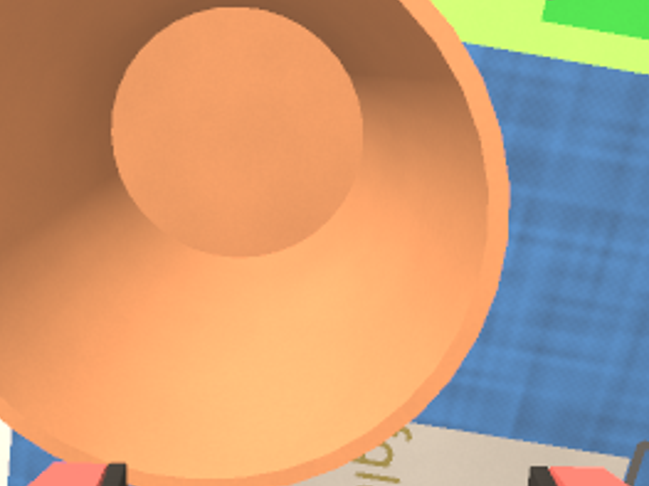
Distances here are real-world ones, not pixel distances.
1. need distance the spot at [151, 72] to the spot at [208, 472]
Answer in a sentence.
Between the spot at [151, 72] and the spot at [208, 472], the distance is 9.4 cm.
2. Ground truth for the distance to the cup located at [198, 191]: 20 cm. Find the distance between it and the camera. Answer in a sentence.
The distance between the lens and the cup located at [198, 191] is 20 cm.
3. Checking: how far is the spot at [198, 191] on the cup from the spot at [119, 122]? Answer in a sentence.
Measured point to point, the spot at [198, 191] on the cup and the spot at [119, 122] are 2.4 cm apart.
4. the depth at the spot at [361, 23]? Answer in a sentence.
The depth of the spot at [361, 23] is 14.6 cm.
